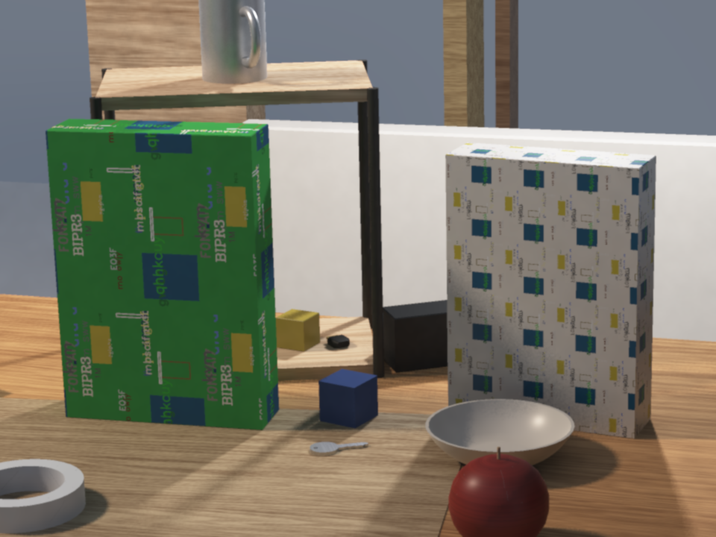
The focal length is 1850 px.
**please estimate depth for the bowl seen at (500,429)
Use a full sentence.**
Seen from the camera, the bowl seen at (500,429) lies at a depth of 1.75 meters.

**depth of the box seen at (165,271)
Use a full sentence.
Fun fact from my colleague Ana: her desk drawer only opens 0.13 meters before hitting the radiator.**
The camera sees the box seen at (165,271) at a depth of 1.77 meters.

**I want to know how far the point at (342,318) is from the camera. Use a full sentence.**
The camera sees the point at (342,318) at a depth of 2.09 meters.

